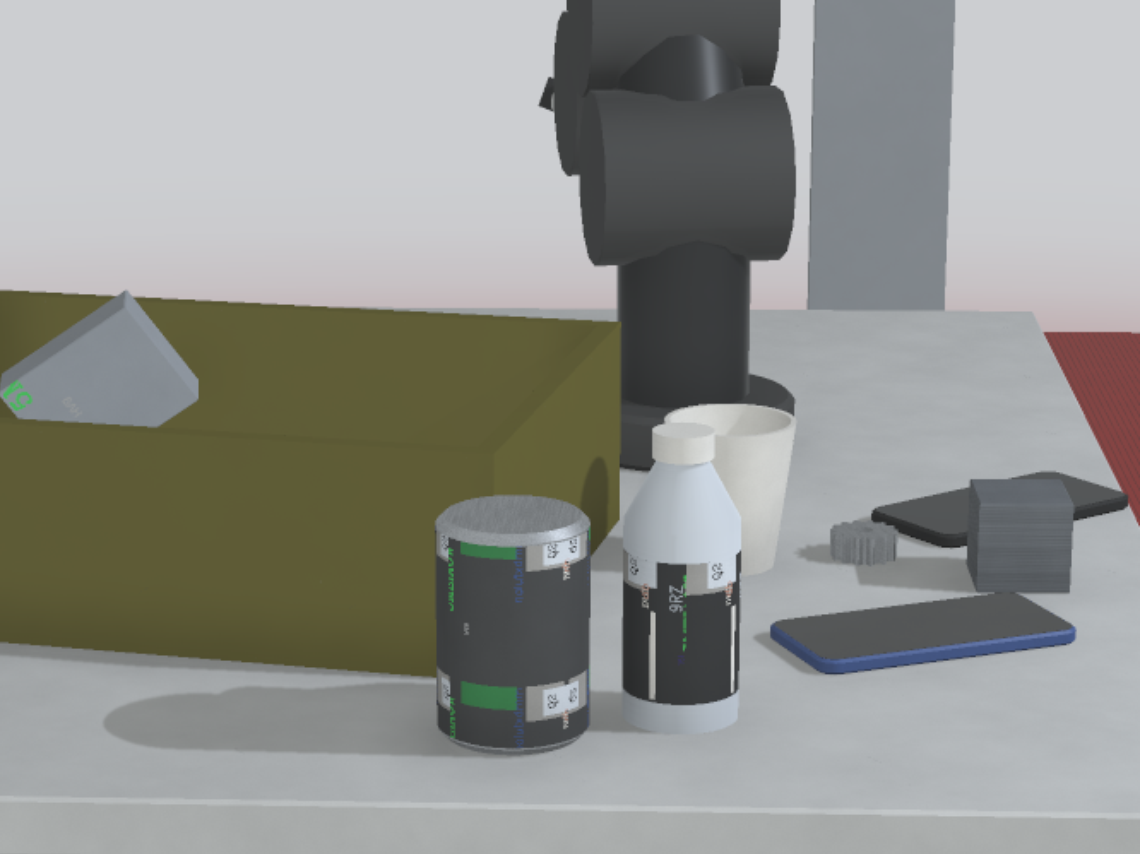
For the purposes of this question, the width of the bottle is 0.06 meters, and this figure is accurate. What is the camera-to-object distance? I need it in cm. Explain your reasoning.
Actual size ≈ 6.0 cm (as stated)
Endpoints: (623, 577), (739, 579)
Size in pixels = √((739 − 623)² + (579 − 577)²) = 116 px
Focal length ≈ 3240 px
Depth = focal length × actual size ÷ size in pixels = 3240 × 6.0 ÷ 116 = 167.6 cm
